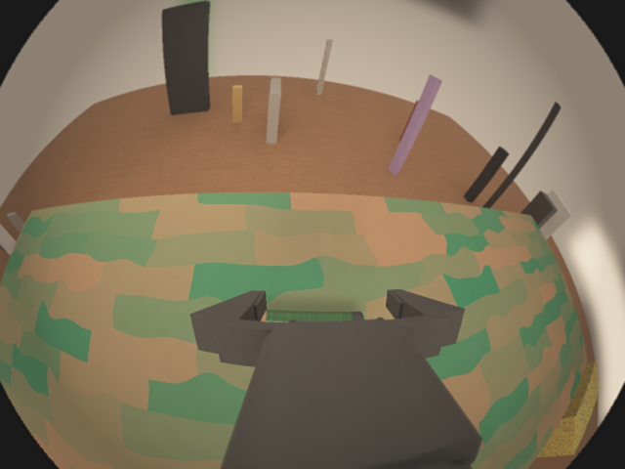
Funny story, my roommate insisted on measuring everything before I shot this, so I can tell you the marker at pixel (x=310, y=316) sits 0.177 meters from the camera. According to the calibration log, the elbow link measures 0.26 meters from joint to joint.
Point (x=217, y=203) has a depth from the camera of 0.256 meters.
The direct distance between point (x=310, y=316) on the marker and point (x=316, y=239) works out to 0.097 meters.
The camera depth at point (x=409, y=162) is 1.952 meters.
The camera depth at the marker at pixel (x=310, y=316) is 0.177 meters.
